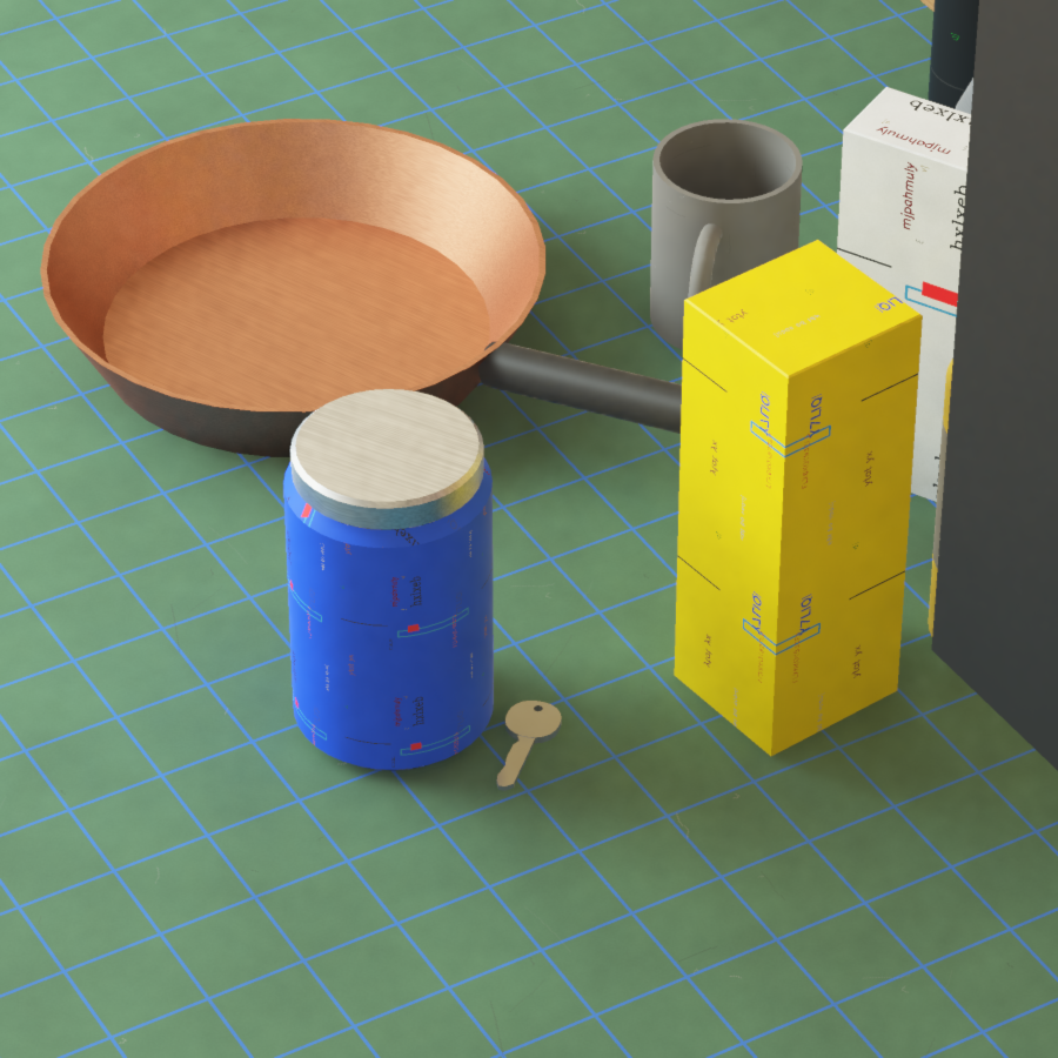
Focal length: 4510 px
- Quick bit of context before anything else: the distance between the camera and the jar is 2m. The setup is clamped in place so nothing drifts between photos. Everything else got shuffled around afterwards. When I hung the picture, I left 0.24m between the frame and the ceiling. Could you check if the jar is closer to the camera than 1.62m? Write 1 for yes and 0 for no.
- 0
